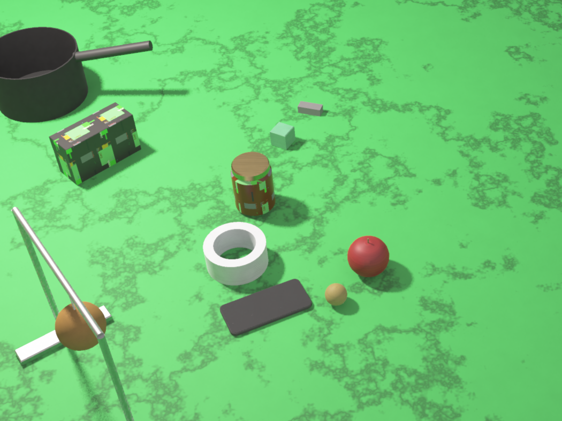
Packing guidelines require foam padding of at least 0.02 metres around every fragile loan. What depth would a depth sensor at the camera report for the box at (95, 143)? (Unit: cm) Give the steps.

True size ≈ 16.7 cm
Opposite edges: (58, 163), (134, 123)
Size in pixels = √((134 - 58)² + (163 - 123)²) = 86 px
Focal length ≈ 900 px
Distance = focal length × true size / size in pixels = 900 × 16.7 / 86 = 174.8 cm
